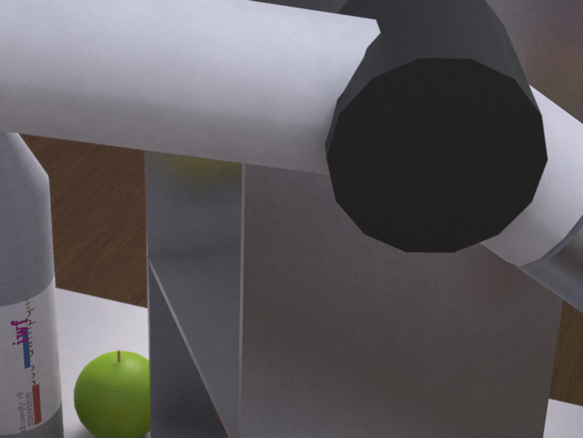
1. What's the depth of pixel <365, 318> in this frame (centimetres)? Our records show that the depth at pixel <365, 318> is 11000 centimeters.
I think there's been a mix-up: it looks like 77.3 centimeters, not 11000 centimeters.
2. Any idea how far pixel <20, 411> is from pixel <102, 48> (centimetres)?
Estimated: 60 centimeters.
